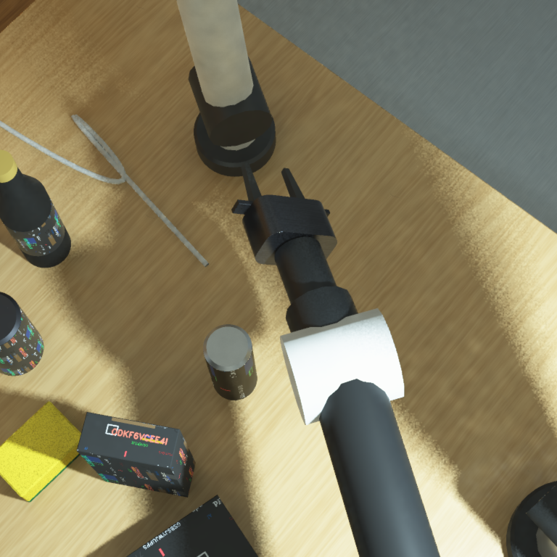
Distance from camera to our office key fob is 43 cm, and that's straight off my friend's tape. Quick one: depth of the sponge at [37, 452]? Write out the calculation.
Physical size ≈ 9.4 cm
Opposite edges: (6, 482), (70, 422)
Size in the image = √((70 − 6)² + (482 − 422)²) = 88 px
Focal length ≈ 1140 px
Depth = focal length × physical size / size in the image = 1140 × 9.4 / 88 = 121.8 cm
